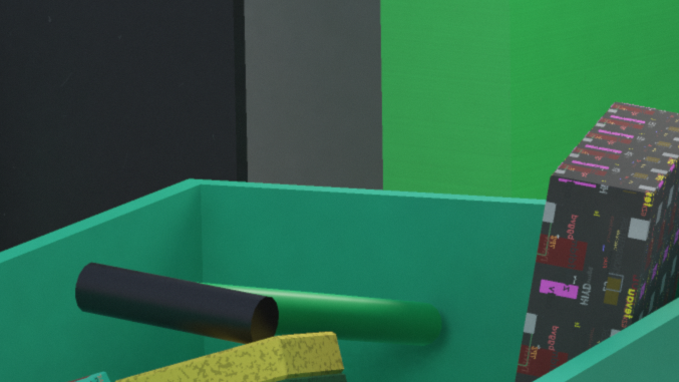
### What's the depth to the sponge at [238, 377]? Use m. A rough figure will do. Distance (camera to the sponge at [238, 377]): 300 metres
Roughly 2.3 metres. The 300 metres figure must have the wrong number or unit.

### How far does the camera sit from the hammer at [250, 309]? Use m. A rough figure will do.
~2.3 metres

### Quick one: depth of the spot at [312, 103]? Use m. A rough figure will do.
~6.1 metres

